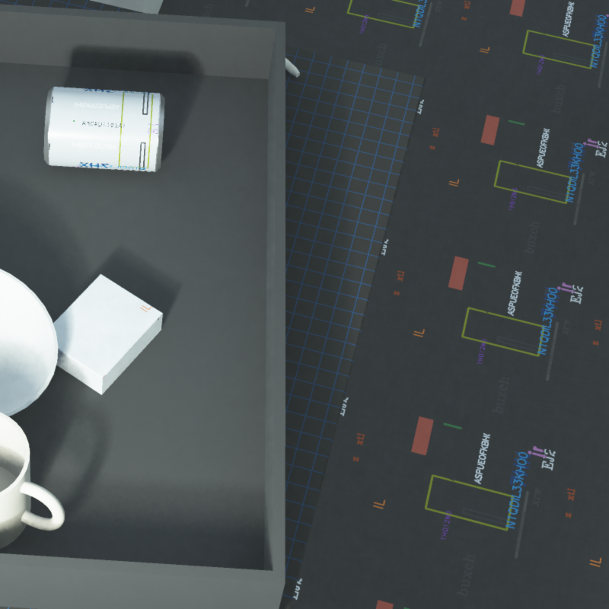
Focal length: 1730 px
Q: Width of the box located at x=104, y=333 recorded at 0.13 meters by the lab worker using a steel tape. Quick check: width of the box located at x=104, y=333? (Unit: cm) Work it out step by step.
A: Physical size ≈ 13.0 cm (from the question)
There's nothing to calculate: the width is 13.0 cm.
